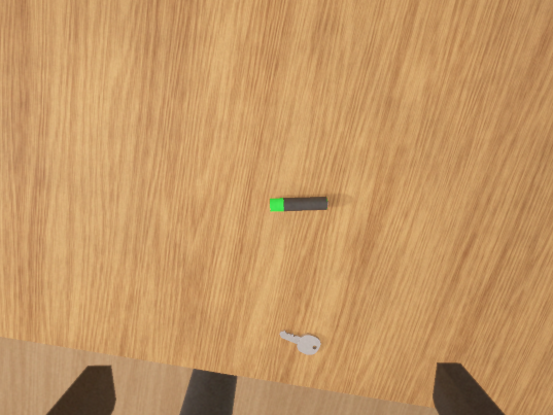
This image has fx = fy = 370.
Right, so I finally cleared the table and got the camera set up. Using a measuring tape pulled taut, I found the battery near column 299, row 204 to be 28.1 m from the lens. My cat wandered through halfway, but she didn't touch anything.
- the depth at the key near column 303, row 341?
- Estimated at 32.4 cm.
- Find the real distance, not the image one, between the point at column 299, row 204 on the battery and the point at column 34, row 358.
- That's roughly 117.7 cm.
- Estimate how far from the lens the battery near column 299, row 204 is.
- 28.1 m can't be right. It looks like about 28.1 cm.
